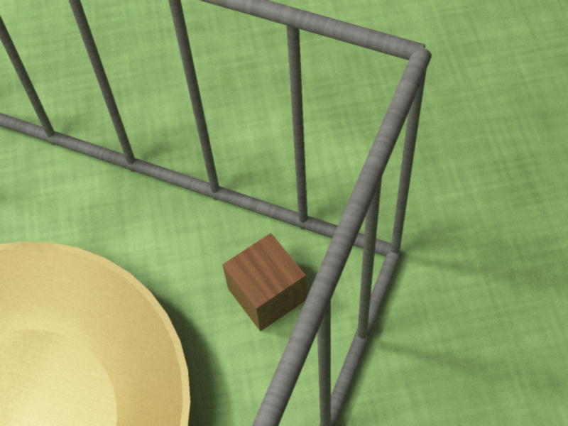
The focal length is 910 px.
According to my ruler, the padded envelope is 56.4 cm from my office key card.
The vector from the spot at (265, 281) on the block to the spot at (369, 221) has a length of 10 cm.
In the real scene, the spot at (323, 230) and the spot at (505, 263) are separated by 8.7 cm, point to point.
